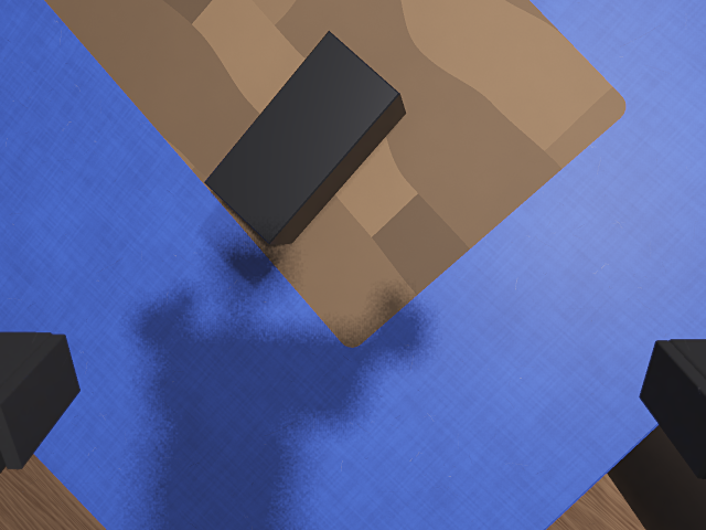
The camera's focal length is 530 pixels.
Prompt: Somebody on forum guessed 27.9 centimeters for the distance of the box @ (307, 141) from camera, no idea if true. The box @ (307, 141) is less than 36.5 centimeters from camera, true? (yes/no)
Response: yes

